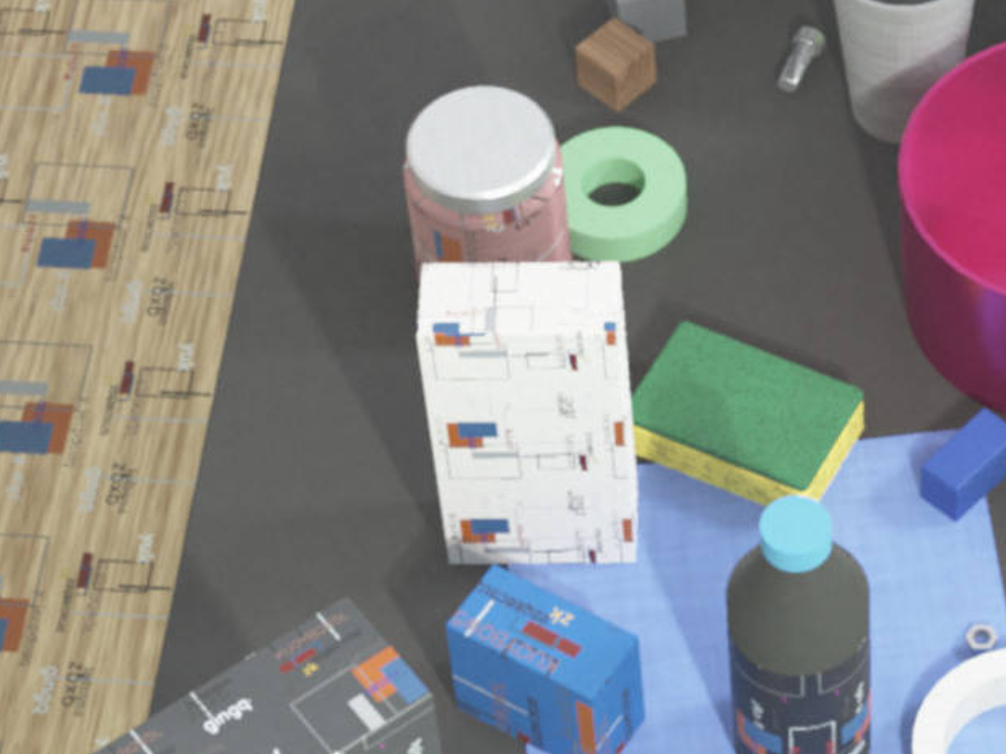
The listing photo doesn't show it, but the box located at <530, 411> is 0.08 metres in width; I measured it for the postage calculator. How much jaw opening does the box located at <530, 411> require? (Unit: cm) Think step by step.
Physical size: about 8.0 cm (given)
Answer: 8.0 cm
